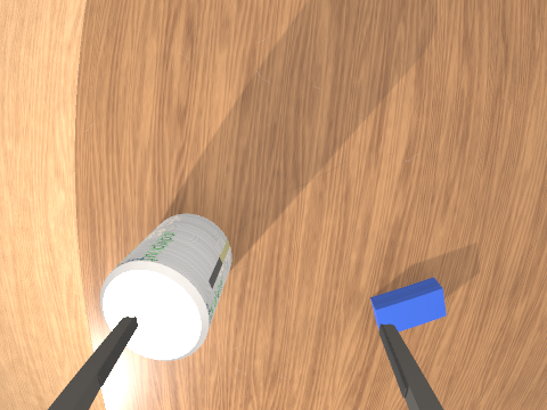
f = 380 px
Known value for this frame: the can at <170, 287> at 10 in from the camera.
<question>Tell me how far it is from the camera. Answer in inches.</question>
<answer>10 in</answer>
